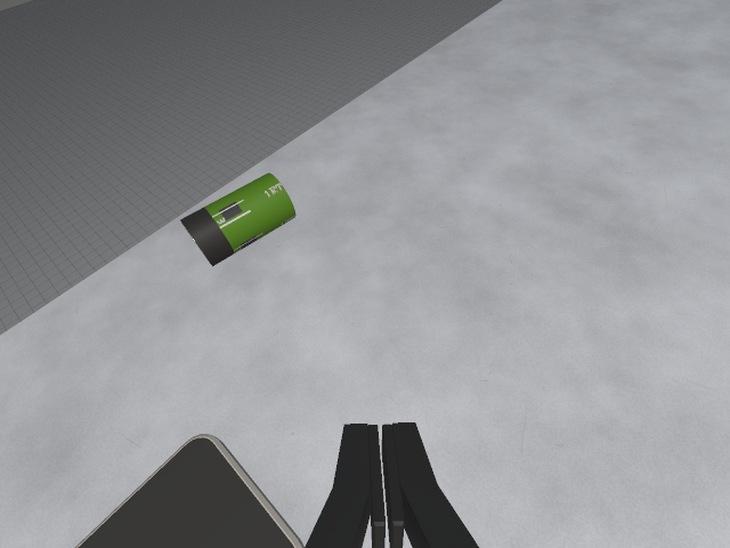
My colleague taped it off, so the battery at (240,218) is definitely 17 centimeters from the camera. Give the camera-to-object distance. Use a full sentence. The range from the camera to the battery at (240,218) is 17 centimeters.
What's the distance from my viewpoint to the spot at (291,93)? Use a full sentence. The range from the camera to the spot at (291,93) is 129.7 centimeters.
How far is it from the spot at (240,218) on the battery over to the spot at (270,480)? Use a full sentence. From the spot at (240,218) on the battery to the spot at (270,480) it is 10.9 centimeters.
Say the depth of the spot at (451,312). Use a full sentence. Along the camera's viewing axis, the spot at (451,312) is 15.4 centimeters out.
